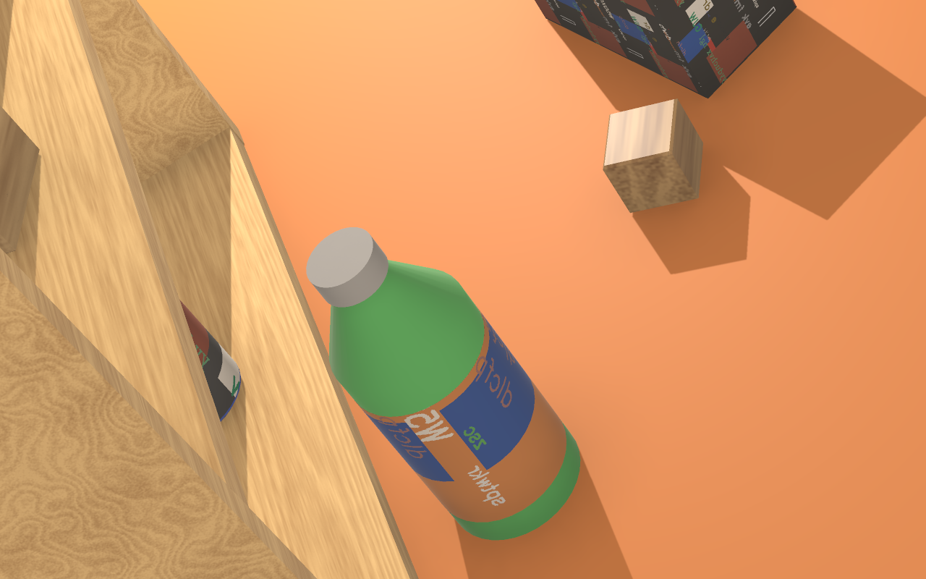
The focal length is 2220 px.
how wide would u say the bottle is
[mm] Somewhere near 62 millimeters.
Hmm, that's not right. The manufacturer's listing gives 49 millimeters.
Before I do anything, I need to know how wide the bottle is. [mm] 49 millimeters wide.
